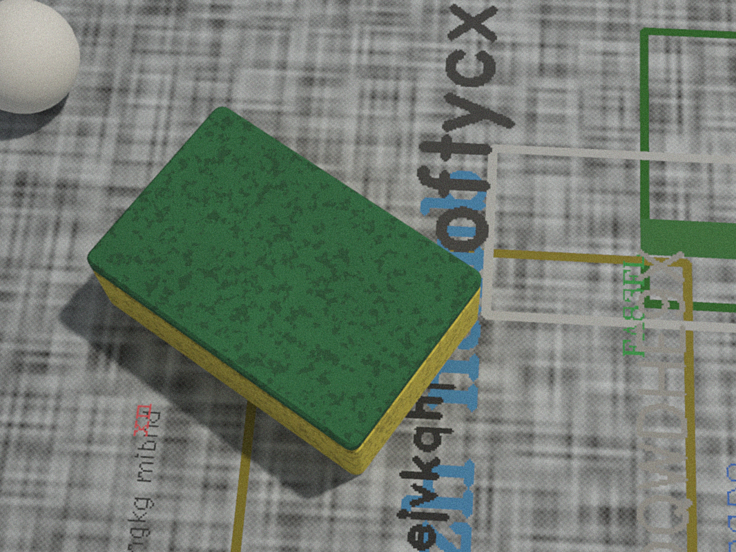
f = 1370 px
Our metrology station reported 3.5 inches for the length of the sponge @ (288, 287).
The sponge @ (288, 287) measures 2.4 inches across.
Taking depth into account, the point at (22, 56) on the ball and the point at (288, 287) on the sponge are 3.9 inches apart.
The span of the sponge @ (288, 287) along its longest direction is 3.5 inches.
